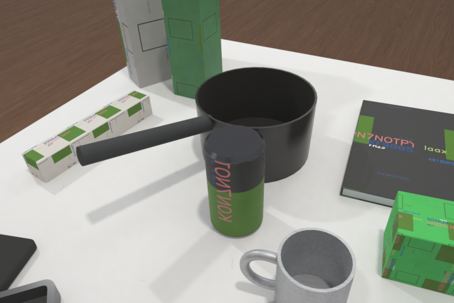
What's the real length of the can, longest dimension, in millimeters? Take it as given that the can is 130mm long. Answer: It's 130mm long.
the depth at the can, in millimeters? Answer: The camera is 389mm from the can.
